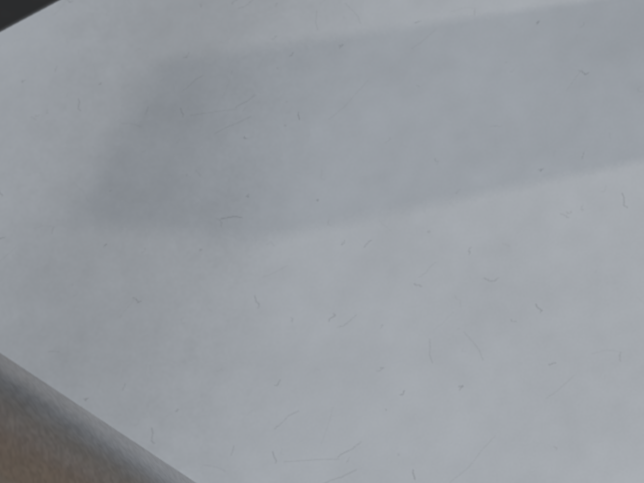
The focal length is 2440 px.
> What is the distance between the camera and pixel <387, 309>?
104.1 cm
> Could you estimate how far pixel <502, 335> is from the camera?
100.4 cm
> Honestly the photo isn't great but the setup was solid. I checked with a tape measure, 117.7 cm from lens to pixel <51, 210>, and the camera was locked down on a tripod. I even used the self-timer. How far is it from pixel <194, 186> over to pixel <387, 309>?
14.5 cm
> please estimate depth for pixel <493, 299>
101.8 cm
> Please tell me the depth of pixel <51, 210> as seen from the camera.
117.7 cm
